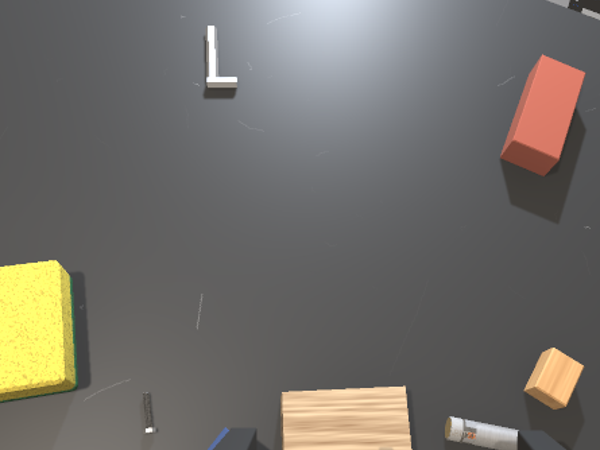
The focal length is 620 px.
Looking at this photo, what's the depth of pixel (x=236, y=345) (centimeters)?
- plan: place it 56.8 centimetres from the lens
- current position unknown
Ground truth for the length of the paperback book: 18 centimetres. 40.1 centimetres
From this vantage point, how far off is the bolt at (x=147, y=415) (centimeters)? 37.6 centimetres
